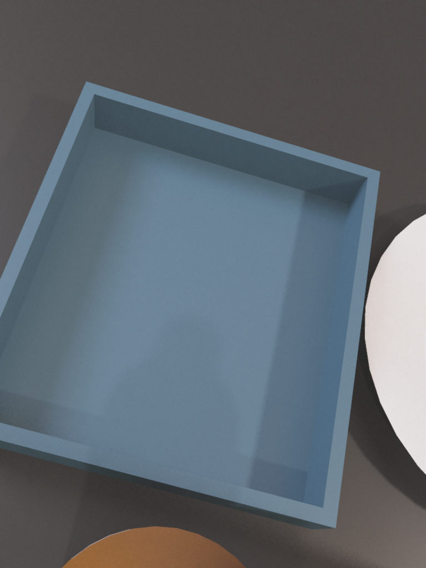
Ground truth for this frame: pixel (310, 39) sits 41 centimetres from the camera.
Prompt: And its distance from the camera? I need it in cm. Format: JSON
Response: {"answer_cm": 41}

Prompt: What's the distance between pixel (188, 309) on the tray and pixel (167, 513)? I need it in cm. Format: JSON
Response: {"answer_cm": 10}

